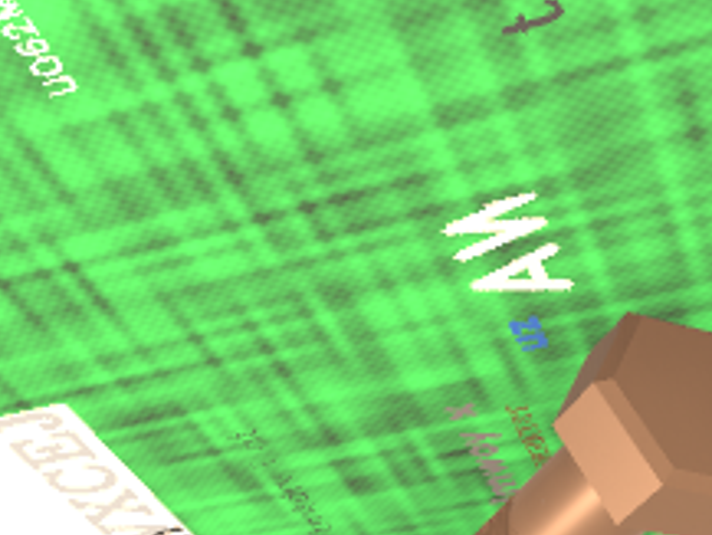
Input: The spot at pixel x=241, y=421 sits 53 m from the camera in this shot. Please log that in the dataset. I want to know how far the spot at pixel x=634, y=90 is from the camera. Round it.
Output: Looks like 0.14 m.
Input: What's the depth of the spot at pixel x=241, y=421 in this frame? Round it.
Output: It looks closer to 0.19 m, so I'd double-check that 53 m.
